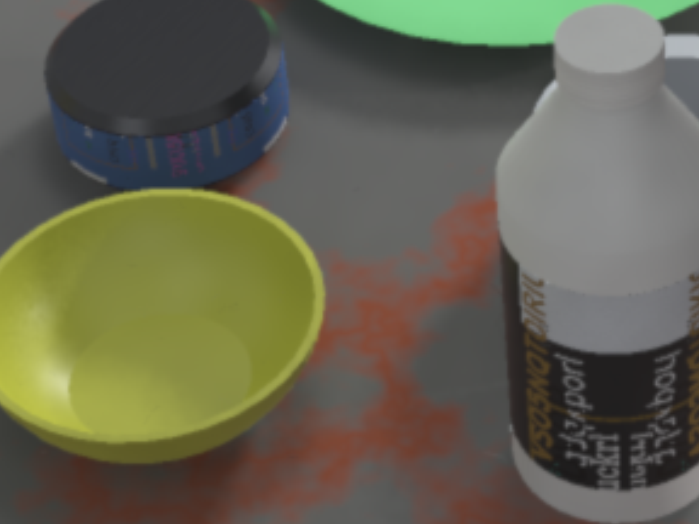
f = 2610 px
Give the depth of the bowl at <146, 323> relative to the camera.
34.2 in
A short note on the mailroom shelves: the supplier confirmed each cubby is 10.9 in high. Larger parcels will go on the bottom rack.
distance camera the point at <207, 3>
37 in
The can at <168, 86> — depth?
35.7 in
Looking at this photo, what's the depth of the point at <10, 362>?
33.1 in
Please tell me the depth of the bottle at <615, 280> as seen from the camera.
28.4 in
